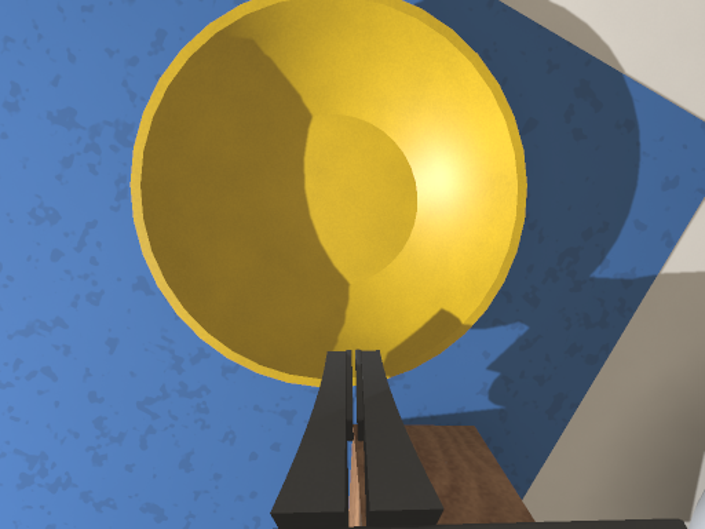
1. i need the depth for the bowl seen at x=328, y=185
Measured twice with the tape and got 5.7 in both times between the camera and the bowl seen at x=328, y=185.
5.7 in
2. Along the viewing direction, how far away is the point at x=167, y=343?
Roughly 6.1 in
